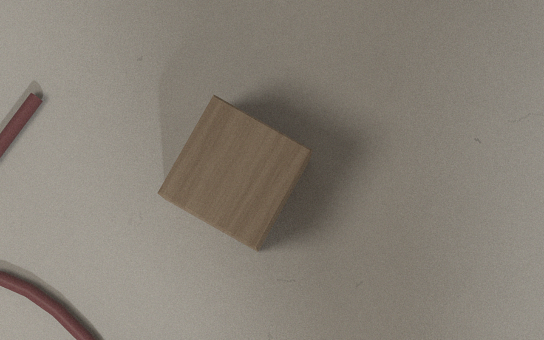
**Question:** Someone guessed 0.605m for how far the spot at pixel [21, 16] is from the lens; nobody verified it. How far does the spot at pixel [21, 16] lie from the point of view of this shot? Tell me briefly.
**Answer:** Looks like 0.509m.

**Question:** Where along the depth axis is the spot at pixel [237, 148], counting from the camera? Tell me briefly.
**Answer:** About 0.468m.

